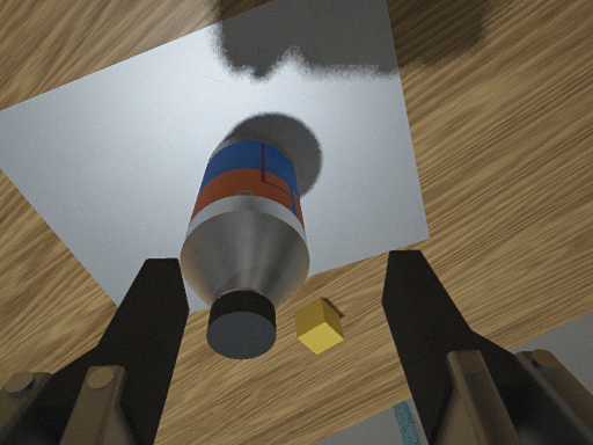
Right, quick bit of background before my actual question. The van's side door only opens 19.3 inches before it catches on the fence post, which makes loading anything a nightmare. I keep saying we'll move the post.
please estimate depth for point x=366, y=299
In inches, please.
15
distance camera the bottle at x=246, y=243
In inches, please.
7.1
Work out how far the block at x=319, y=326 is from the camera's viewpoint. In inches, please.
13.8
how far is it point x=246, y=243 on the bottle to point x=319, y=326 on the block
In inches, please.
7.7
